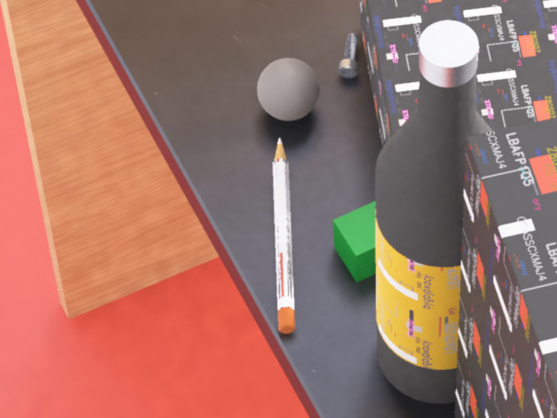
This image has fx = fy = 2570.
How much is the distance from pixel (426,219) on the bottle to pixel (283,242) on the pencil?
Measured point to point, pixel (426,219) on the bottle and pixel (283,242) on the pencil are 0.23 m apart.

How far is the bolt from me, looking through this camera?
Relative to the camera, the bolt sits at a depth of 1.66 m.

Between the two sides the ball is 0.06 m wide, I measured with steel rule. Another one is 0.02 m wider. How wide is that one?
Going by the figure you gave, it's 0.08 m.

